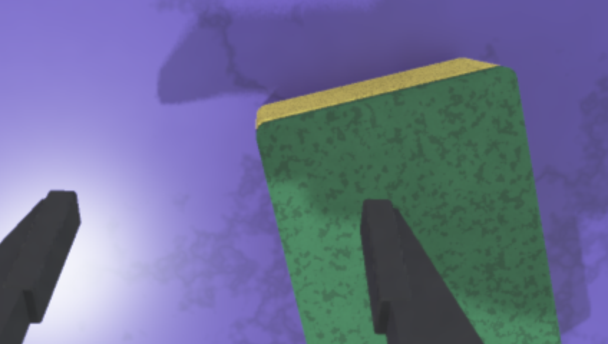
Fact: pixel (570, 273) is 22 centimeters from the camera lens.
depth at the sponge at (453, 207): 17 centimeters
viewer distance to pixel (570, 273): 22 centimeters
